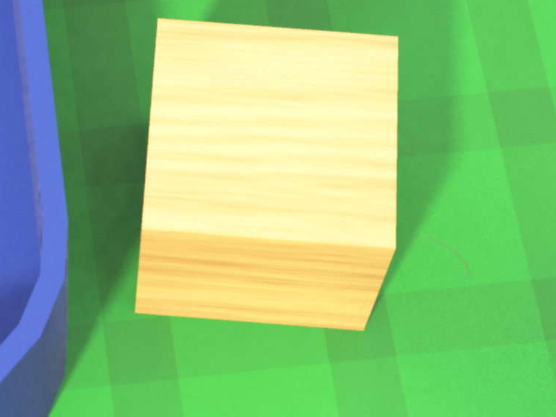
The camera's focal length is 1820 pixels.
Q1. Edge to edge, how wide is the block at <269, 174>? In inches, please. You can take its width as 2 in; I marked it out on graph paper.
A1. 2 in

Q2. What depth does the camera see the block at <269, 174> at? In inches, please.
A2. 14.5 in

